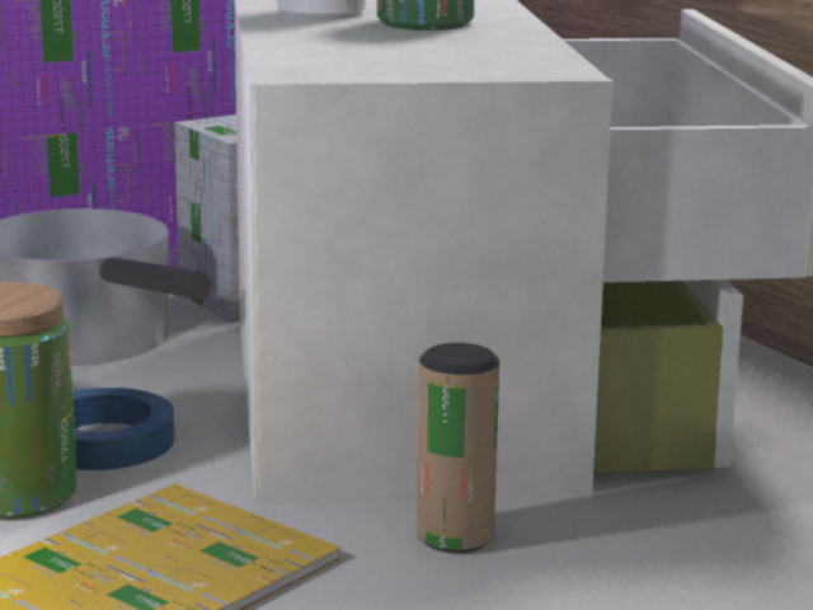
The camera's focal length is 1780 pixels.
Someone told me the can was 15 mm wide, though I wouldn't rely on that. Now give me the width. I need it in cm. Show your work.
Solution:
Depth ≈ 117.6 cm
Opposite edges: (418, 447), (496, 449)
Size in pixels = √((496 - 418)² + (449 - 447)²) = 78 px
Actual size = depth · size in pixels / focal length = 117.6 · 78 / 1780 = 5.2 cm
